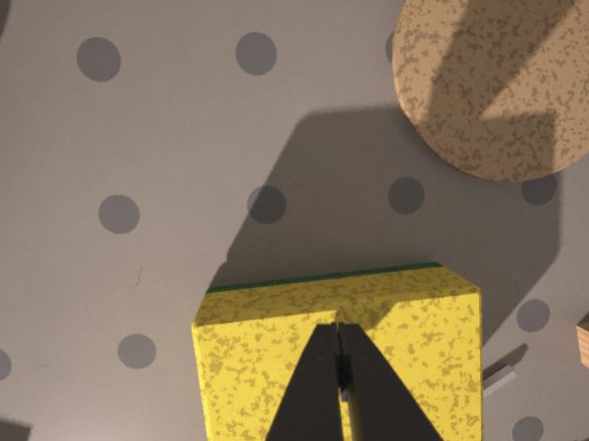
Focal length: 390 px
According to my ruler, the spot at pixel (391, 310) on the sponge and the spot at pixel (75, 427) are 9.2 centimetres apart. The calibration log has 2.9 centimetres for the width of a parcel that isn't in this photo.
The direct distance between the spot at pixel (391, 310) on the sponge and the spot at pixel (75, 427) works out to 9.2 centimetres.
